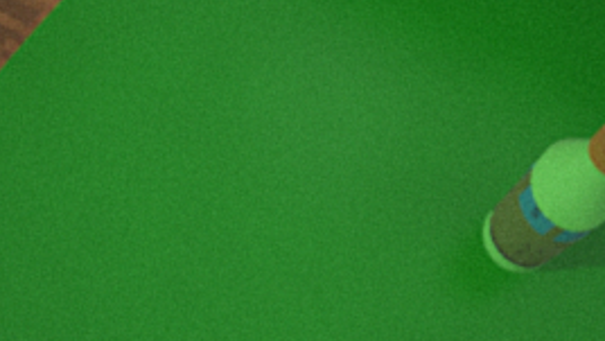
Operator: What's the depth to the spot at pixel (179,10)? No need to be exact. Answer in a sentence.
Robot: The z-distance from the camera to the spot at pixel (179,10) is 53 centimetres.
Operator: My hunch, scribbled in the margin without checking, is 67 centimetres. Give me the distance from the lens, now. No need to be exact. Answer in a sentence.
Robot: The z-distance from the camera to the spot at pixel (179,10) is 53 centimetres.
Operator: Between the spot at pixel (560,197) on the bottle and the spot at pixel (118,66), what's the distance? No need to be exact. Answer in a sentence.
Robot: The 3D distance between the spot at pixel (560,197) on the bottle and the spot at pixel (118,66) comes to 37 centimetres.
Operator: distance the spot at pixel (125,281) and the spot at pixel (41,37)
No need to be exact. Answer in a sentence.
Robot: Going straight from the spot at pixel (125,281) to the spot at pixel (41,37) covers 24 centimetres.
